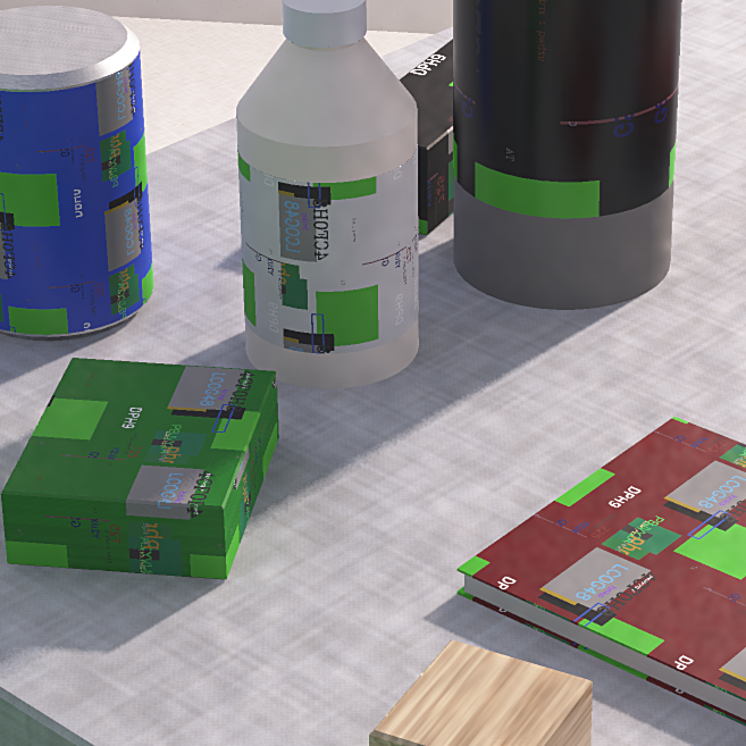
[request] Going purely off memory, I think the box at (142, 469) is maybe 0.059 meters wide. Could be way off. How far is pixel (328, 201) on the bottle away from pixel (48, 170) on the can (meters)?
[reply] The segment joining pixel (328, 201) on the bottle and pixel (48, 170) on the can has a length of 0.109 meters.
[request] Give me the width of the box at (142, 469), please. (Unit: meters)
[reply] The true width of the box at (142, 469) is 0.083 meters.
